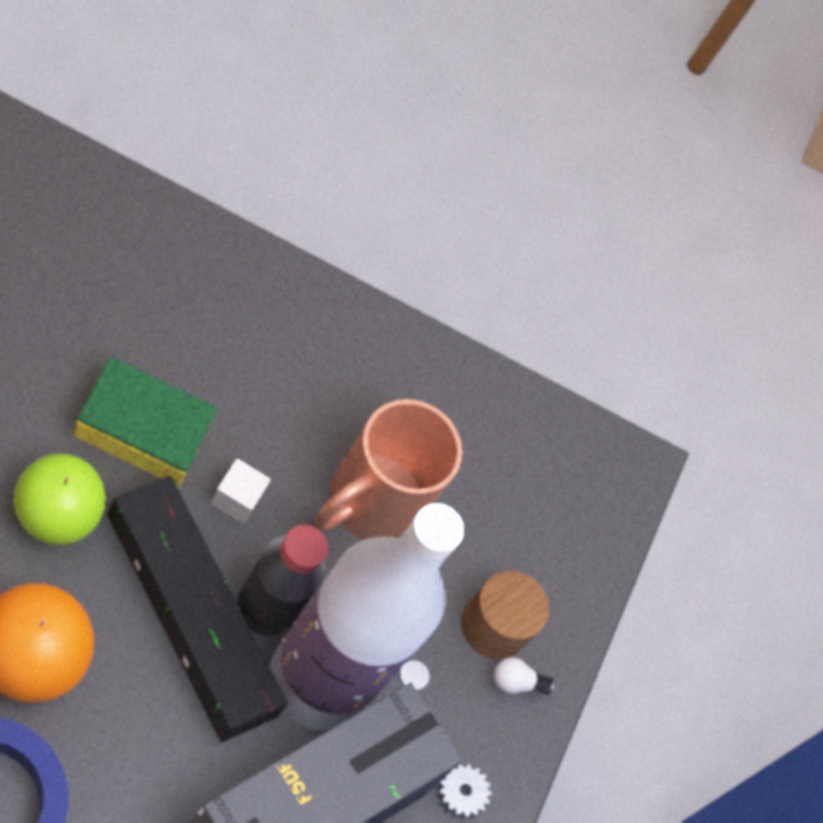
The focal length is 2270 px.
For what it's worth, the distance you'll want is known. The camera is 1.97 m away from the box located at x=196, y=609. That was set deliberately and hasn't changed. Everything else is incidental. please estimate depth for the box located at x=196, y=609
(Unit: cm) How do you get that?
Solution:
Depth ≈ 197.0 cm, as given
Answer: 197.0 cm
